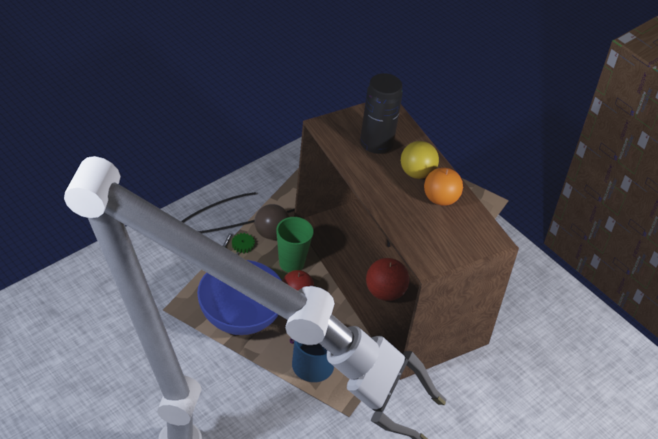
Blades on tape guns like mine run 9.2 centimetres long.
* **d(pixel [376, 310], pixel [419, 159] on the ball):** 33 centimetres
